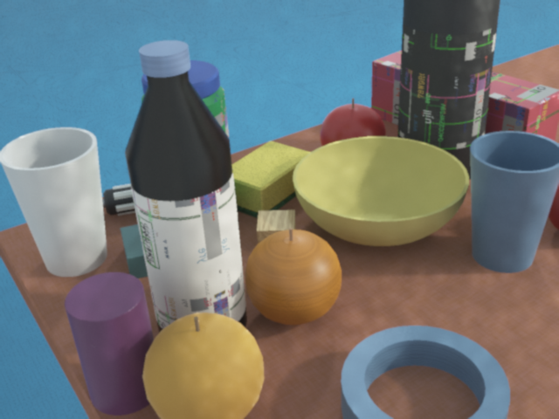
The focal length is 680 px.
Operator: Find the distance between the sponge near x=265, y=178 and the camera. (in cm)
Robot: 65.1 centimeters
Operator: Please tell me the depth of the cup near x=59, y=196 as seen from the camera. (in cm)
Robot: 54.3 centimeters
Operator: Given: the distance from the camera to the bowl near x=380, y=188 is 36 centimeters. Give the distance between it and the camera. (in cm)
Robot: 36 centimeters
